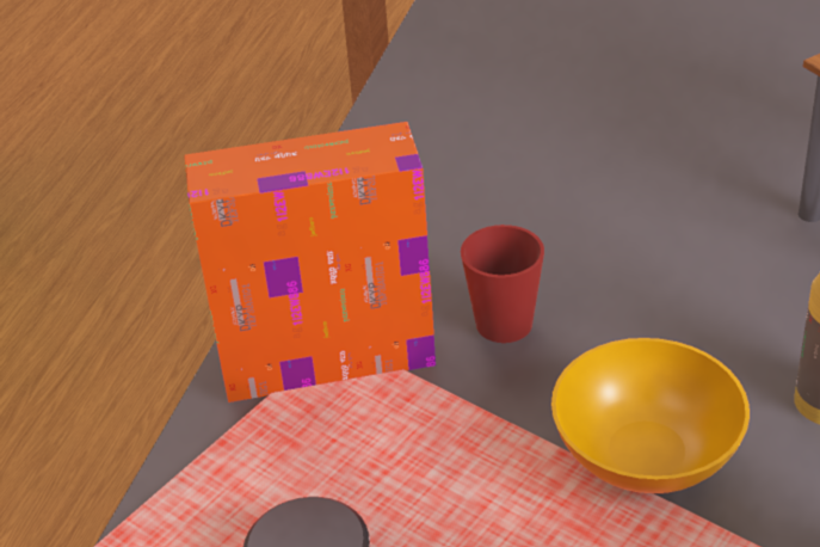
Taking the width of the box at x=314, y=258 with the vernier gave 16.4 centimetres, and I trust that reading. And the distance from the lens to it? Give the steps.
Actual span ≈ 16.4 cm (your figure)
Endpoints: (204, 279), (426, 241)
Span in the image = √((426 − 204)² + (279 − 241)²) = 225 px
Focal length ≈ 1380 px
Distance from the camera = focal length × actual span ÷ span in the image = 1380 × 16.4 ÷ 225 = 100.6 cm
